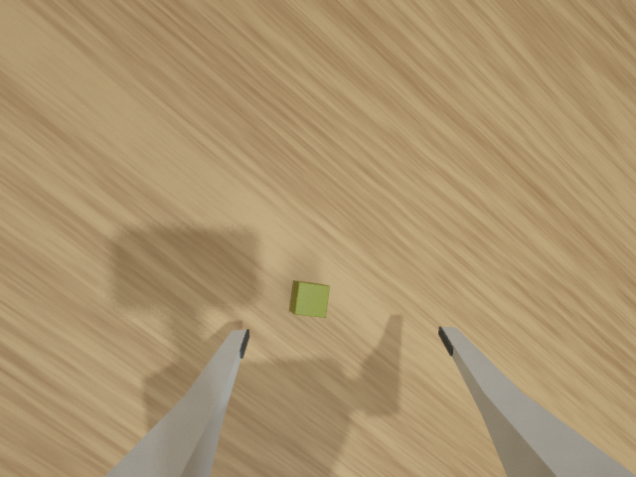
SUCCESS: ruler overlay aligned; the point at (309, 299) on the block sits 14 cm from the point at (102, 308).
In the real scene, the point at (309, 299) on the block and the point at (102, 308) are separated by 14 cm, point to point.
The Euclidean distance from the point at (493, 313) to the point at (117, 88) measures 34.3 cm.
